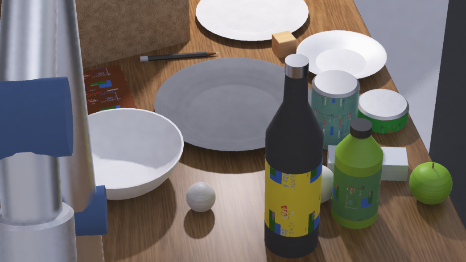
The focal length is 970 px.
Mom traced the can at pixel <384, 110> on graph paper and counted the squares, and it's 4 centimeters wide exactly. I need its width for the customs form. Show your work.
Actual size = 4.0 cm (your figure)
So the width is 4.0 cm.
